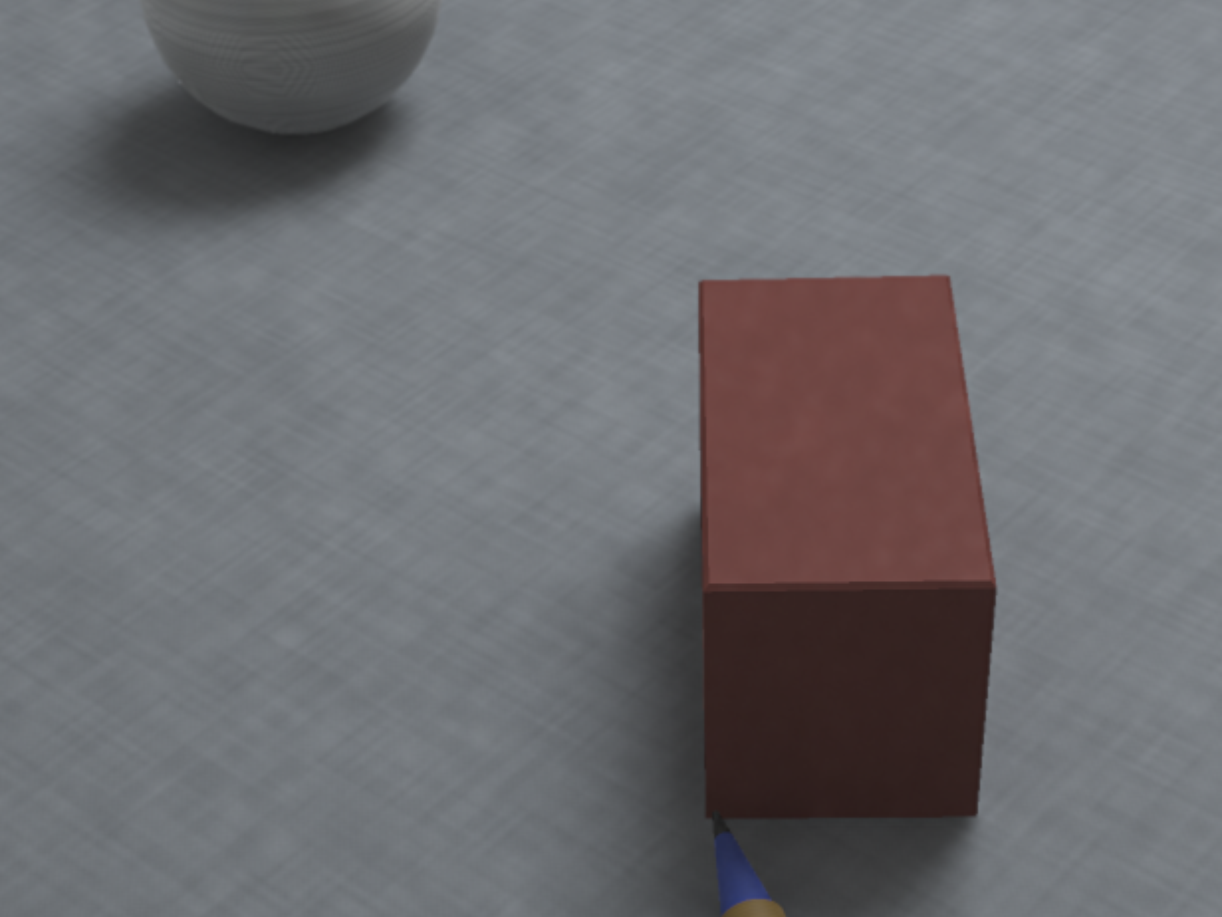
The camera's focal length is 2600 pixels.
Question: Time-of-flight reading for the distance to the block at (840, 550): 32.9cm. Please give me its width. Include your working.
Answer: Distance from the camera = 32.9 cm (your figure)
Edge pixels: (701, 549), (988, 545)
Size in pixels = sqrt((988 - 701)^2 + (549 - 545)^2) = 287 px
Real size = distance from the camera * size in pixels / focal length = 32.9 * 287 / 2600 = 3.6 cm
